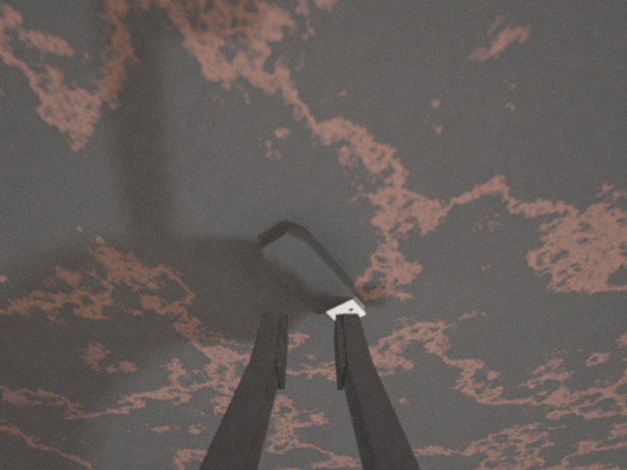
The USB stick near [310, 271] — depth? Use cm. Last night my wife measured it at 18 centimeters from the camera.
18
